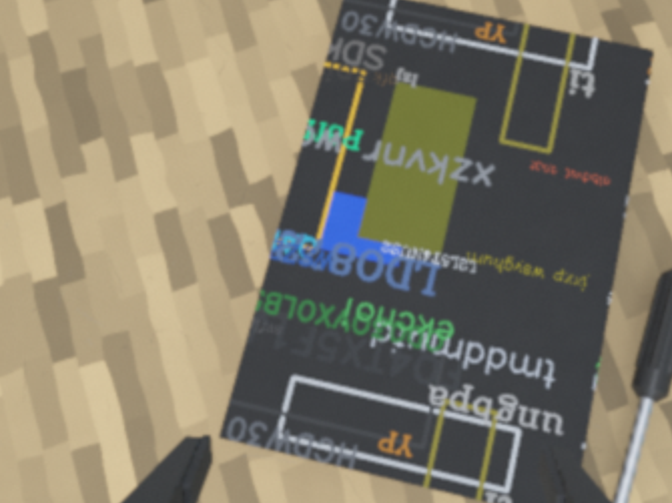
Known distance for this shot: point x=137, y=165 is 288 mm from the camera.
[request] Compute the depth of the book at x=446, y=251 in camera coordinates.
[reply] roughly 252 mm
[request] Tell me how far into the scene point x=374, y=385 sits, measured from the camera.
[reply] roughly 242 mm
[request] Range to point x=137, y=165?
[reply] 288 mm
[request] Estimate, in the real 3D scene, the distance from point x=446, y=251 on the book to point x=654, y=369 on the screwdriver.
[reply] roughly 82 mm
